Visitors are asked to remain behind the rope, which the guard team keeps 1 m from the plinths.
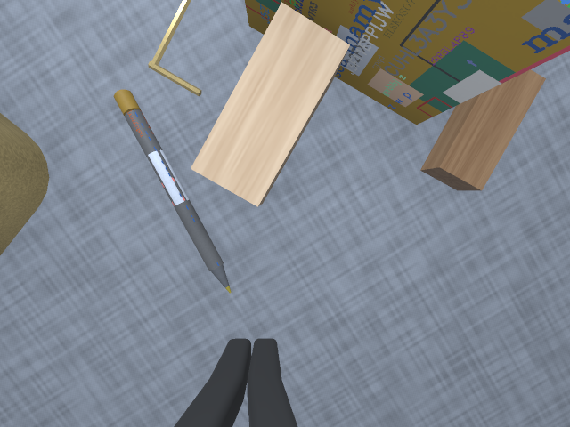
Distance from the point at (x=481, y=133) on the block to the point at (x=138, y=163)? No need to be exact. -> Around 0.17 m.
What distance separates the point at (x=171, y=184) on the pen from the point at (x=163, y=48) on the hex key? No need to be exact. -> Around 0.07 m.
